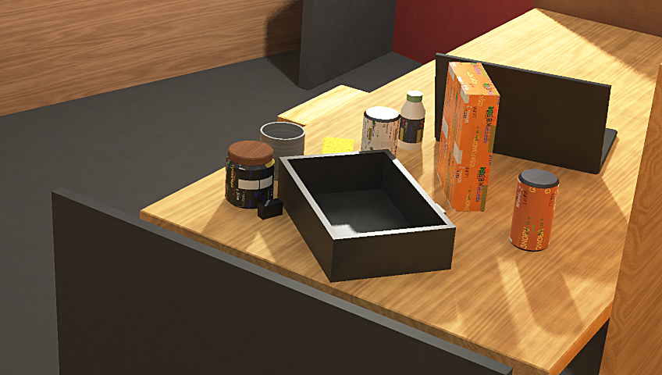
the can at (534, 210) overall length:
0.13 meters
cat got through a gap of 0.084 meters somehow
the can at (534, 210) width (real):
0.06 meters
